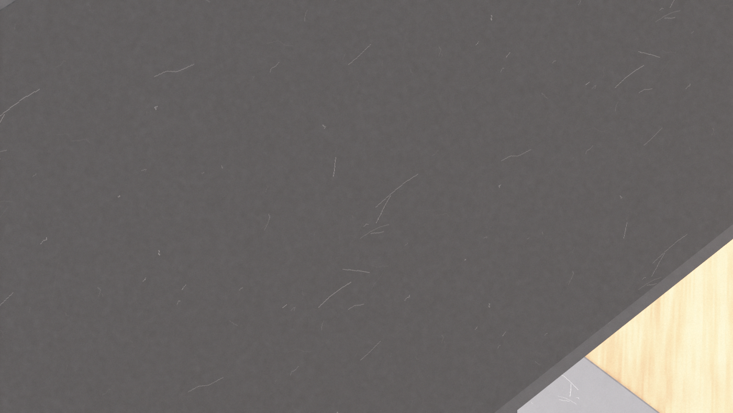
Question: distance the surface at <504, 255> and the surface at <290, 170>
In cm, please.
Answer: 16.2 centimeters.

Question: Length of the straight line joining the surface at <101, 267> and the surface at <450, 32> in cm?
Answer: 15.5 centimeters.

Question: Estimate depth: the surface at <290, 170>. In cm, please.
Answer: 101.3 centimeters.

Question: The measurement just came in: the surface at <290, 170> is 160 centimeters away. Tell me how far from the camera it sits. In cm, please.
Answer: 160 centimeters.

